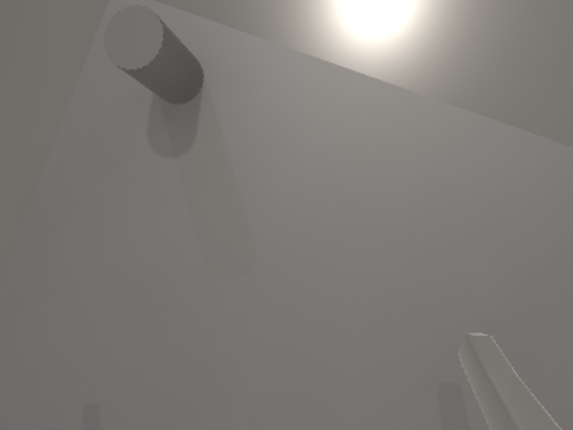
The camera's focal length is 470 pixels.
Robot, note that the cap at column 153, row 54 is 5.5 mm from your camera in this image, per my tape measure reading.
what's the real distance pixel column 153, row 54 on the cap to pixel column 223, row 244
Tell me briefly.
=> 59 mm
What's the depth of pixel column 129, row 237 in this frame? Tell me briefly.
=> Roughly 153 mm.
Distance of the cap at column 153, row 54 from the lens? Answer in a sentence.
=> About 122 mm, going by the photo. Is 5.5 mm a typo?
